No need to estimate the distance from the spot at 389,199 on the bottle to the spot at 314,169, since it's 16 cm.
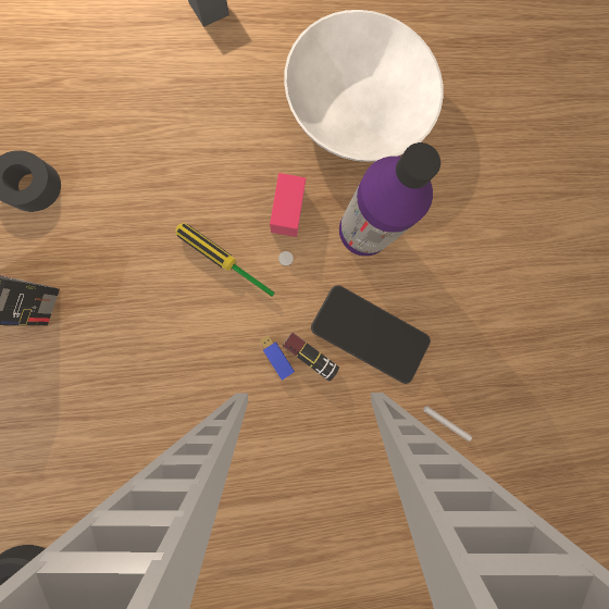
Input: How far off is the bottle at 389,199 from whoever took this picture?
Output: 22.9 cm.
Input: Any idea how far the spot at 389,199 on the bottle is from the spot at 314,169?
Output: 16 cm.
